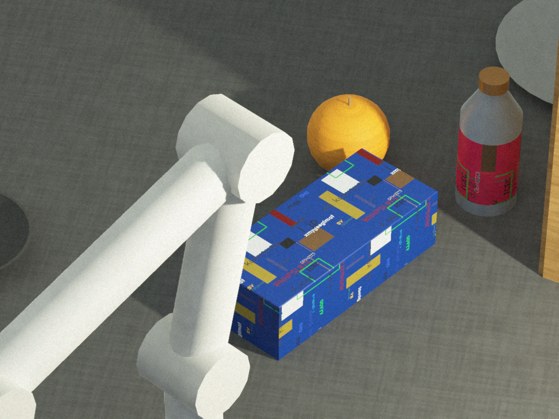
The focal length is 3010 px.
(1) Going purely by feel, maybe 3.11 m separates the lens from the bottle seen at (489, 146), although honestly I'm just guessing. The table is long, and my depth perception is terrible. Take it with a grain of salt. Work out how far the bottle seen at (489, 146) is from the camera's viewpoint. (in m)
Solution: 2.95
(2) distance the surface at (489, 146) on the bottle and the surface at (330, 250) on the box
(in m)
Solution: 0.21
